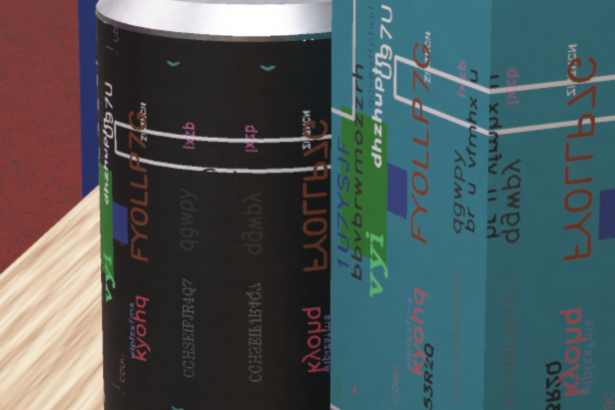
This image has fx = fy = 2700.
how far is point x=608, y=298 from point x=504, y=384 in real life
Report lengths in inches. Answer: approx 0.8 inches
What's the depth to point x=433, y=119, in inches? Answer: 15.1 inches, roughly.
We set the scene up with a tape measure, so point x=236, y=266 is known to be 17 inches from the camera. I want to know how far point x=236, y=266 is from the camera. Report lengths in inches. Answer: That's 17 inches.
